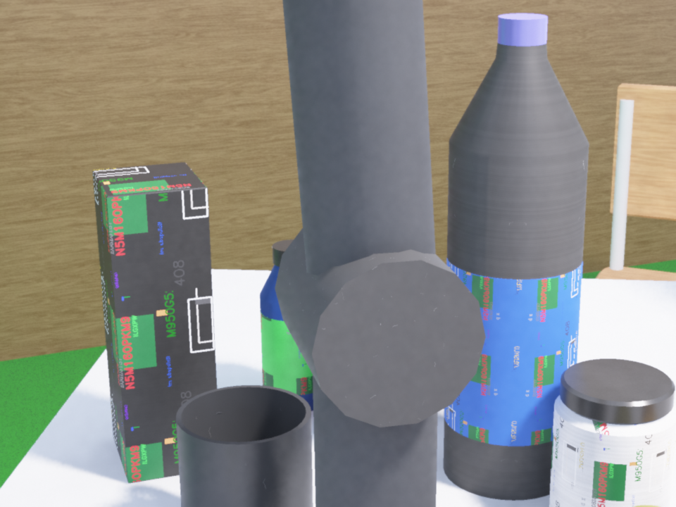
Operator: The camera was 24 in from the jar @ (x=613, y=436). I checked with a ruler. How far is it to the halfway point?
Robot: Going by the figure you gave, it's 12 in.
